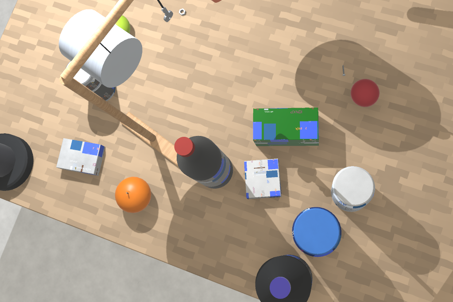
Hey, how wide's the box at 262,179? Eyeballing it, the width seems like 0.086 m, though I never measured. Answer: approximately 0.069 m
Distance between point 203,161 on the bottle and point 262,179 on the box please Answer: approximately 0.212 m
